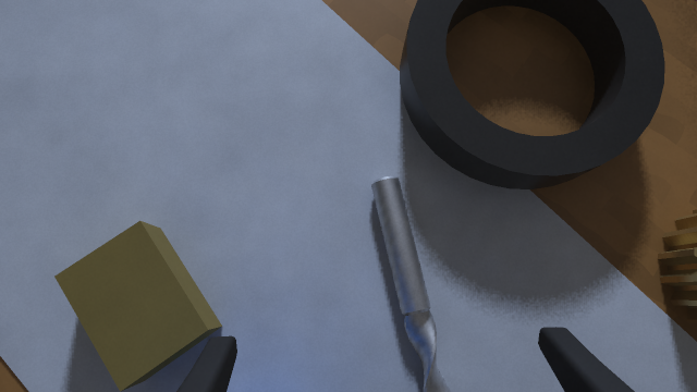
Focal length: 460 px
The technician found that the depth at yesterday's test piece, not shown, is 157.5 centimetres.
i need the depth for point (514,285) 19.5 centimetres
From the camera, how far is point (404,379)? 18.7 centimetres
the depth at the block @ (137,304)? 17.1 centimetres
